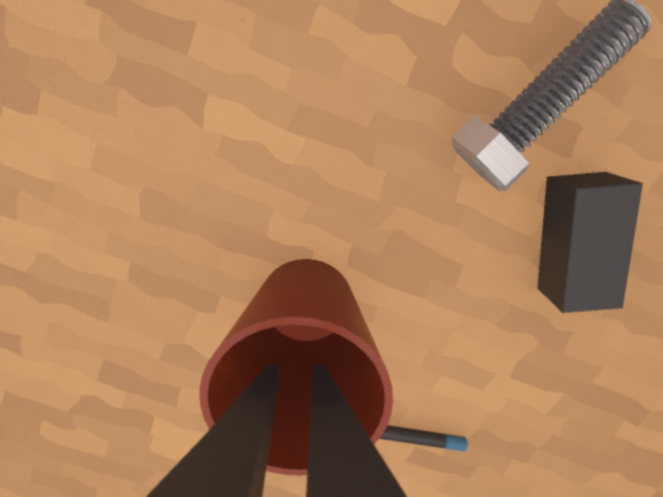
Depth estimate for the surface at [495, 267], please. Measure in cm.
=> 23 centimetres
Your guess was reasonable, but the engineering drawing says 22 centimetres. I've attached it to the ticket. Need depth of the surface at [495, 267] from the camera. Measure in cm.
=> 22 centimetres
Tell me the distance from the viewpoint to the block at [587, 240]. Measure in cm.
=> 19 centimetres
